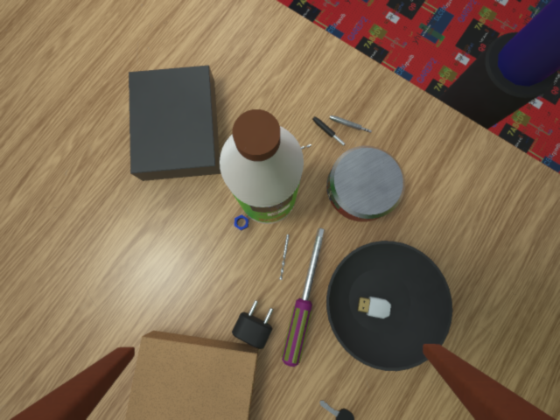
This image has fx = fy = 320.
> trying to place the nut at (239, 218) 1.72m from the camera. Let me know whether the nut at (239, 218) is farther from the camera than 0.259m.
Yes.
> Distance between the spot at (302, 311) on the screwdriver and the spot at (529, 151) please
1.284m.
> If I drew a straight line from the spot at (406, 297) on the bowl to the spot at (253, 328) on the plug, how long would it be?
0.177m.
